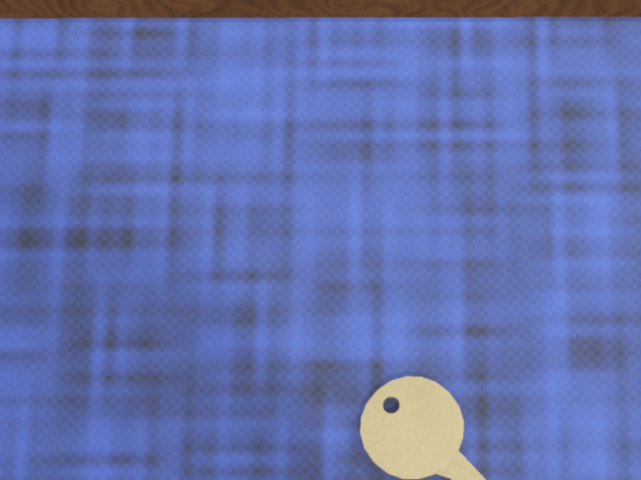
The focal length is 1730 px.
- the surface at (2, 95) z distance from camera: 437 mm
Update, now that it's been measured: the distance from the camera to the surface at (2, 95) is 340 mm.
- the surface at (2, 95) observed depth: 340 mm
